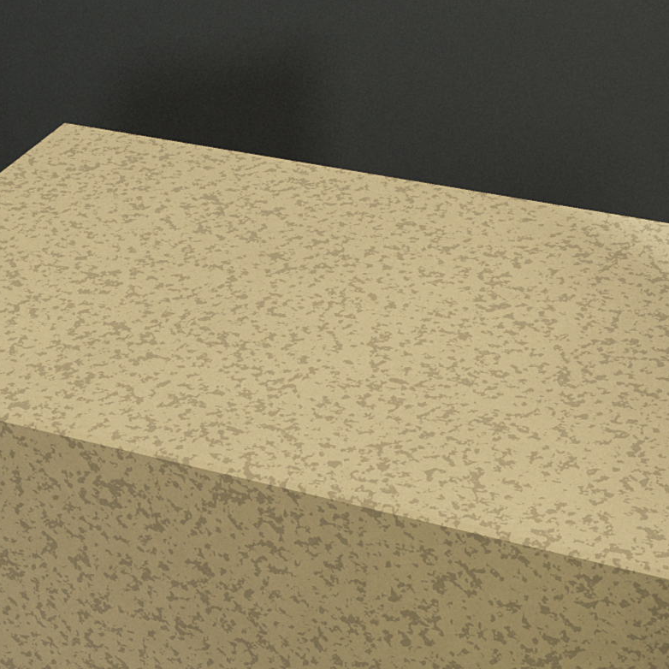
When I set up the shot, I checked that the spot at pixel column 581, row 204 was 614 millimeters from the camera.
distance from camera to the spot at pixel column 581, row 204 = 614 millimeters
